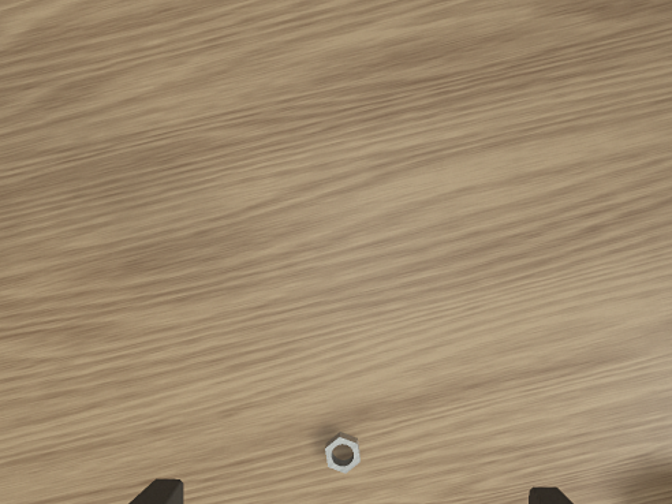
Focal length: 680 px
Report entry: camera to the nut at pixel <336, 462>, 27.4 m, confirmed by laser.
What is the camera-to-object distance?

That 27.4 m doesn't fit this picture. I'd estimate 27.4 centimetres.

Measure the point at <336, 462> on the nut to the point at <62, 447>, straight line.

11.2 centimetres.

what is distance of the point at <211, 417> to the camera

28 centimetres.

